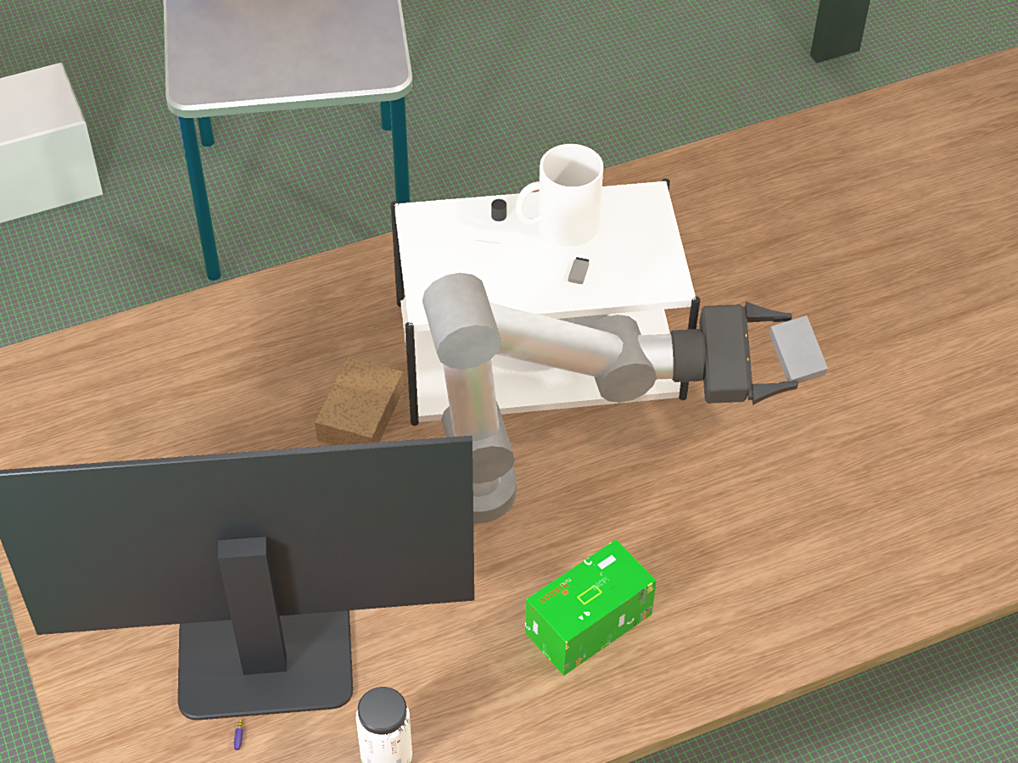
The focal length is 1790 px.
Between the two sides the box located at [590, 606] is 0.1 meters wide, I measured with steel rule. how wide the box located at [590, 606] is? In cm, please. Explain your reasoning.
Physical span ≈ 10.0 cm (from the question)
Answer: 10.0 cm
